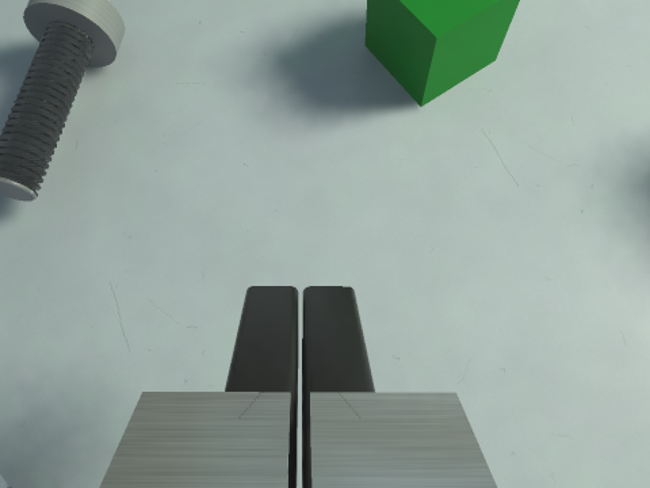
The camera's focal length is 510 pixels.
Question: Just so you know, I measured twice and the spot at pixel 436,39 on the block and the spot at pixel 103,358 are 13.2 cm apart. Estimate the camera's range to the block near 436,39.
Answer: 14.3 cm

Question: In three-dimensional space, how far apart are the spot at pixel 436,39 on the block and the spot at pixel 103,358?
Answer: 13.2 cm

